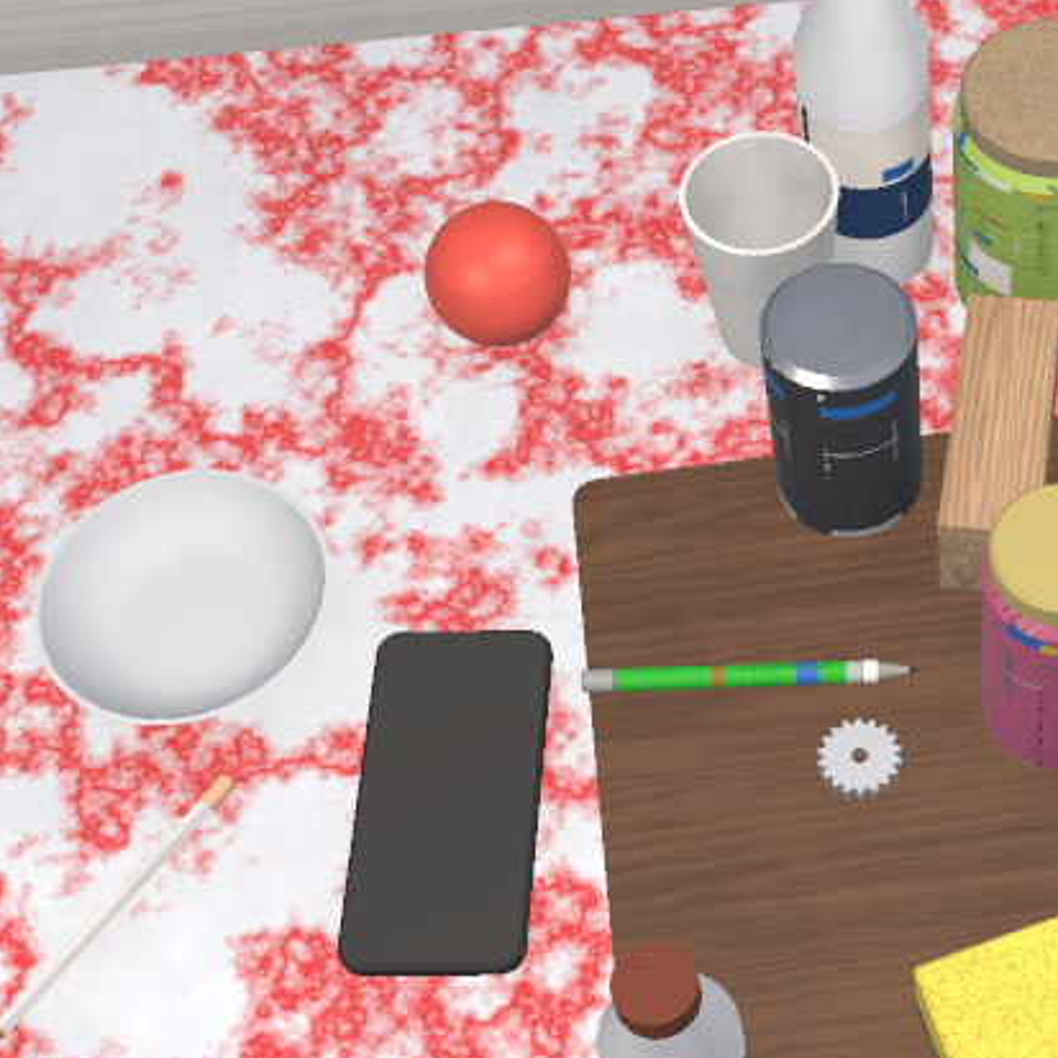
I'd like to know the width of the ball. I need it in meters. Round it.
0.07 m

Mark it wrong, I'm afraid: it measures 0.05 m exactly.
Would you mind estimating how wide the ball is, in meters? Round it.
0.05 m

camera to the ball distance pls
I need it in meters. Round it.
0.87 m

